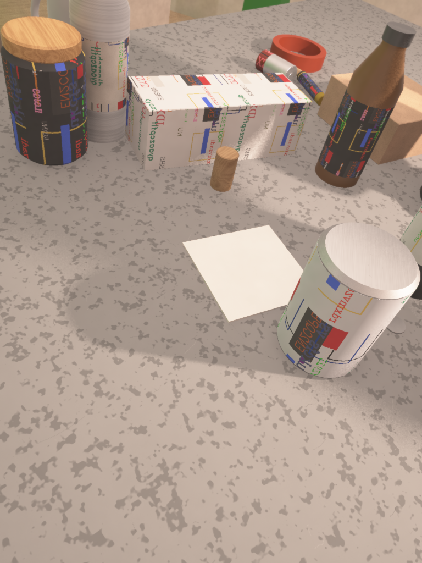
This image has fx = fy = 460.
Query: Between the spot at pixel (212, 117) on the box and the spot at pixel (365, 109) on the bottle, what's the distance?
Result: about 165 millimeters
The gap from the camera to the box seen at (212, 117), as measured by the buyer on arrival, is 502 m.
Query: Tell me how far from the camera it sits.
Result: Roughly 502 millimeters. The 502 m figure must have the wrong number or unit.
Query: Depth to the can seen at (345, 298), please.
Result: about 303 millimeters
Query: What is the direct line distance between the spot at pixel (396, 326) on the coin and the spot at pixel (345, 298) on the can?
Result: about 150 millimeters
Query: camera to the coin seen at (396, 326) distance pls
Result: about 424 millimeters
